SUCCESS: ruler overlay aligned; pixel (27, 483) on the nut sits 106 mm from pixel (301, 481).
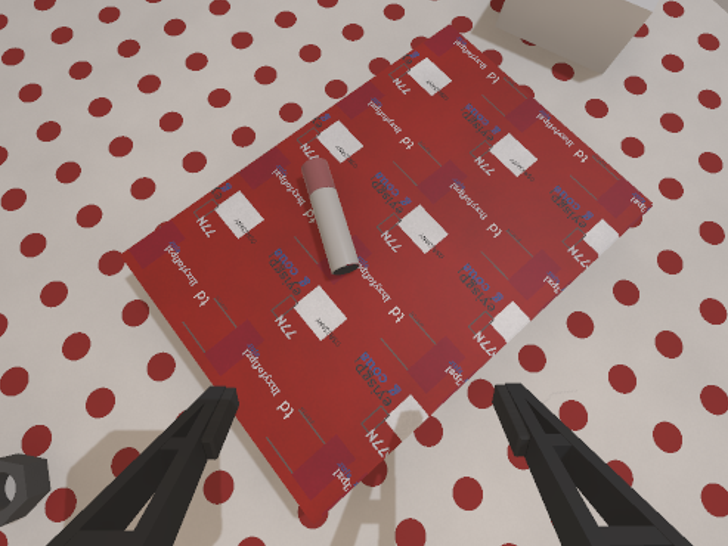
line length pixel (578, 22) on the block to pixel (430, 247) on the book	146 mm
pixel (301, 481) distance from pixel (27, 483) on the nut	106 mm
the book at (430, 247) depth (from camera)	153 mm
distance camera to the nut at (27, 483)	139 mm
